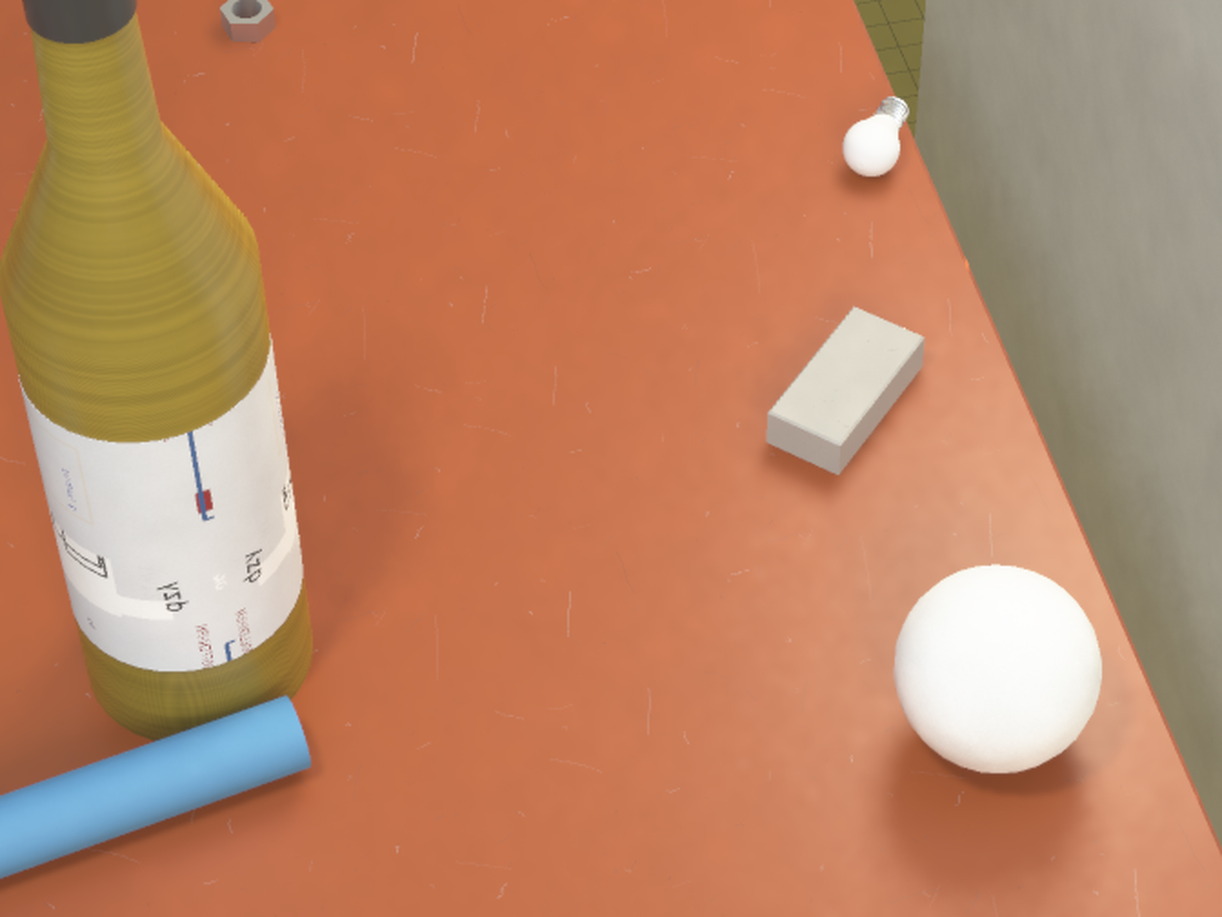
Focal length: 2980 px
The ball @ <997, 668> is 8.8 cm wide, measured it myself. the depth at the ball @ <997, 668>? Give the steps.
Physical size ≈ 8.8 cm (as stated)
Edges: (895, 669), (1101, 669)
Size in the image = 1101 - 895 = 206 px
Depth = focal length · physical size / size in the image = 2980 · 8.8 / 206 = 127.3 cm
